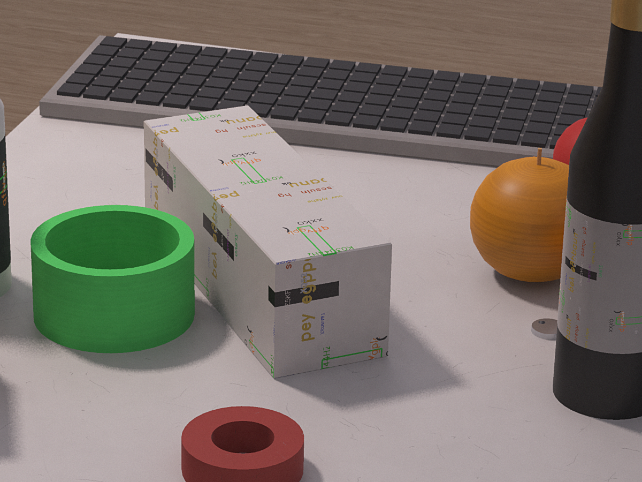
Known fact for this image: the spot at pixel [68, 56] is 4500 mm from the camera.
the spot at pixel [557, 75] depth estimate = 4462 mm
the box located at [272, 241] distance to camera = 1639 mm
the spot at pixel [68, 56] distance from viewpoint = 4500 mm
